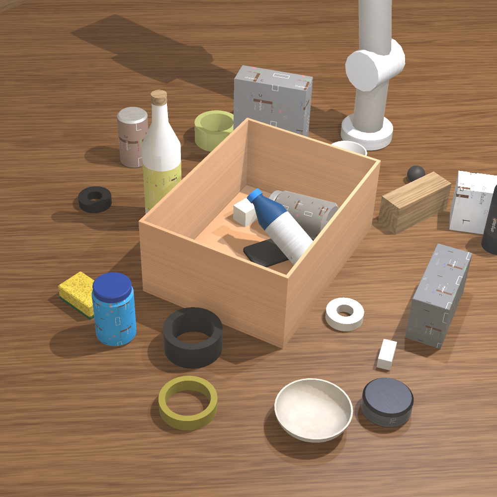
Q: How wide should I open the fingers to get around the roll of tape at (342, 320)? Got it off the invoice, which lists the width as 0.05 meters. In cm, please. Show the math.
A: Actual span ≈ 5.0 cm (your figure)
Answer: 5.0 cm
